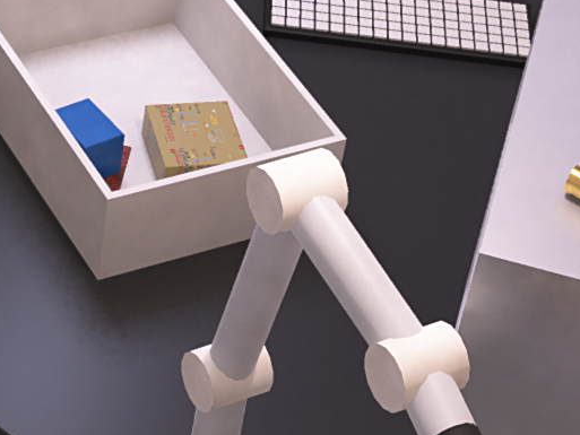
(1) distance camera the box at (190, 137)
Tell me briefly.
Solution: About 8.5 feet from the camera.
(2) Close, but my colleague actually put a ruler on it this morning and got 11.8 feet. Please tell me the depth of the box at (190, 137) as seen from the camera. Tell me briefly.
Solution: 11.8 feet from the camera.
